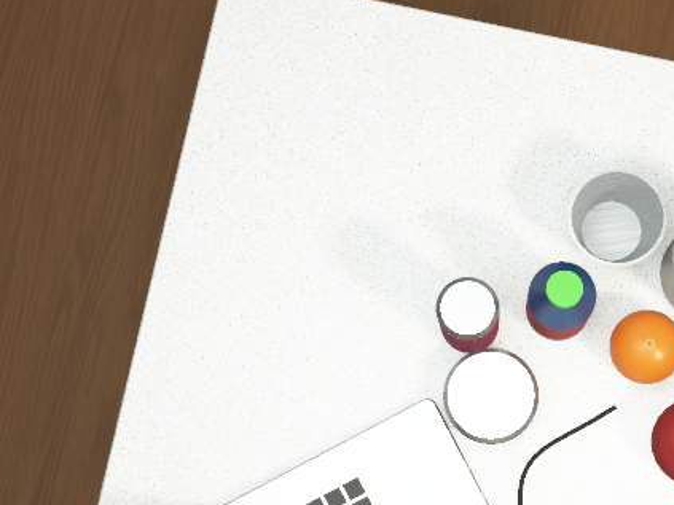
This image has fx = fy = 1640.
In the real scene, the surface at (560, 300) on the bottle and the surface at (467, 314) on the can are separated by 0.08 m, point to point.
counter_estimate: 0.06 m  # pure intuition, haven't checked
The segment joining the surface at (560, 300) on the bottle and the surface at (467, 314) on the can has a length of 0.08 m.
